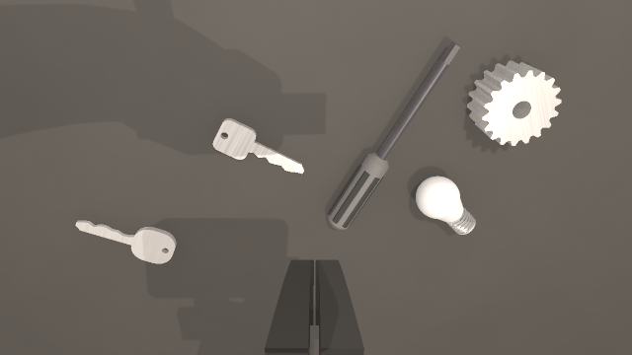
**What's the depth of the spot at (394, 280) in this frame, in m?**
0.282 m

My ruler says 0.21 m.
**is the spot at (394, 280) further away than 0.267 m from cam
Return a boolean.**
False

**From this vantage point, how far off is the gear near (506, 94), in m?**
0.148 m

